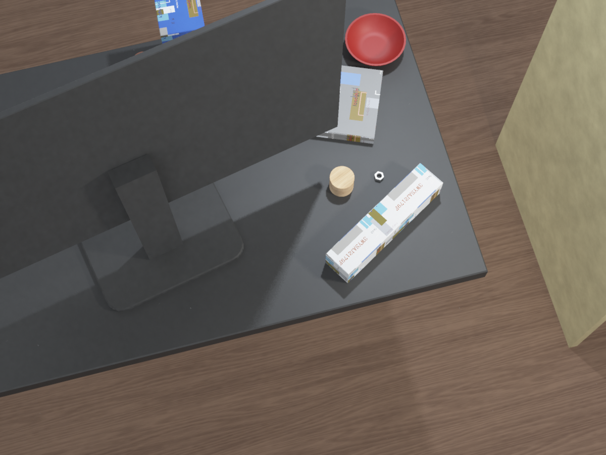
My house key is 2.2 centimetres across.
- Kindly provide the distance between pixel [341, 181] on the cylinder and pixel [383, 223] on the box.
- 9.4 centimetres
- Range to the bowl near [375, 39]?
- 153.9 centimetres
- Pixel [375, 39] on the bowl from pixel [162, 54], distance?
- 62.3 centimetres
